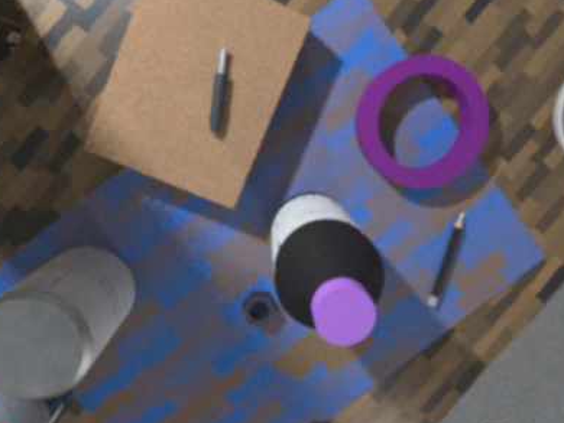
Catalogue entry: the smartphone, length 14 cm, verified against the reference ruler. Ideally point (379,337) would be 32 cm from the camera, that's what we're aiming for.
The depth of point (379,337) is 43.4 cm.
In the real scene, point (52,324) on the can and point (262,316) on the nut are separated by 16.9 cm, point to point.
